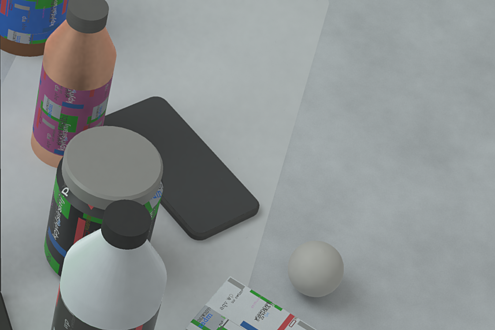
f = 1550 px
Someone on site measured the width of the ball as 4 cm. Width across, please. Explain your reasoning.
Real size ≈ 4.0 cm (from the question)
No estimate is needed, so the answer is 4.0 cm.
